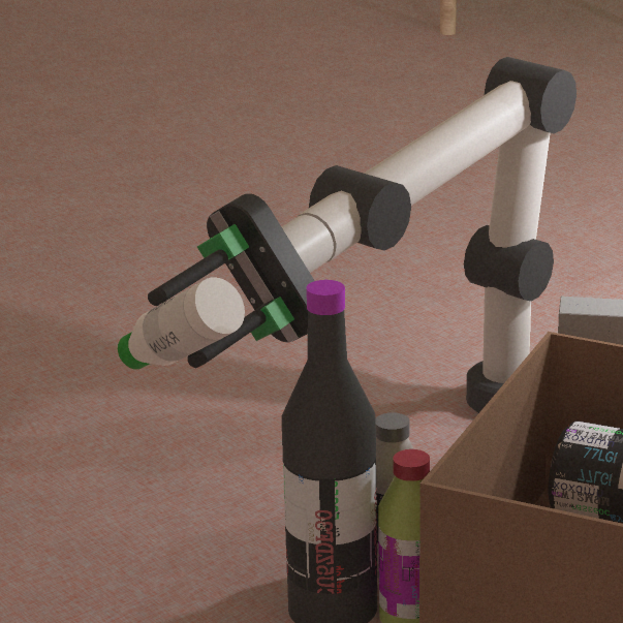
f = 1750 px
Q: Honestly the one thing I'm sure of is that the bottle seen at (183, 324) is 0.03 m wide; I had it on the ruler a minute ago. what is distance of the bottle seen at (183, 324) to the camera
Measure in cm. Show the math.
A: Actual span ~ 3.0 cm (from the question)
Edges: (166, 301), (194, 352)
Span in the image = sqrt((194 - 166)**2 + (352 - 301)**2) = 58 px
Distance = focal length * actual span / span in the image = 1750 * 3.0 / 58 = 90.5 cm
